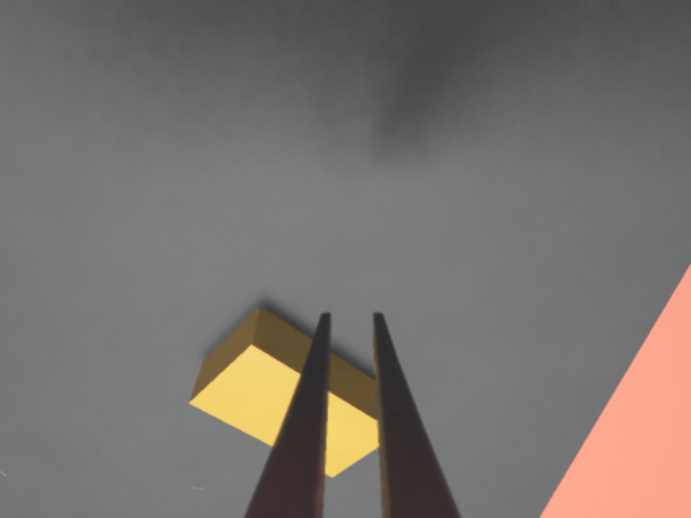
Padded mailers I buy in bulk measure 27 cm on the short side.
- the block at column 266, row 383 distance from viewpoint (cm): 16.9
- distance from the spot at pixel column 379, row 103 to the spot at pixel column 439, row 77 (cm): 1.9
